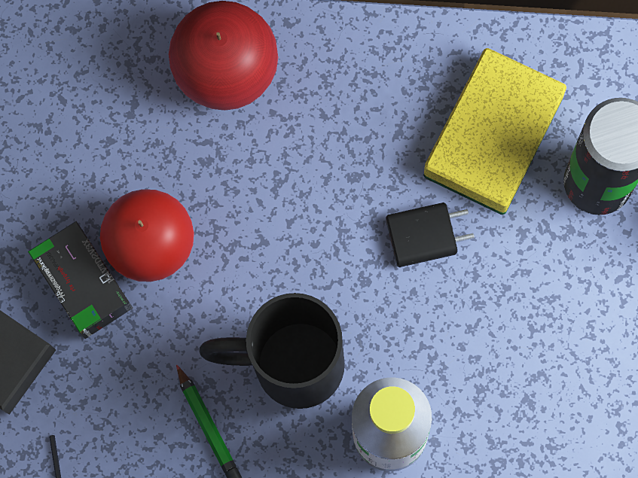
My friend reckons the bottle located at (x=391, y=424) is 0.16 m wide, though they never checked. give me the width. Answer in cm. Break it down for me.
Distance ≈ 118.0 cm
Opposite edges: (352, 424), (430, 424)
Span in pixels = 430 − 352 = 78 px
Focal length ≈ 1730 px
Actual span = distance × span in pixels ÷ focal length = 118.0 × 78 ÷ 1730 = 5.3 cm
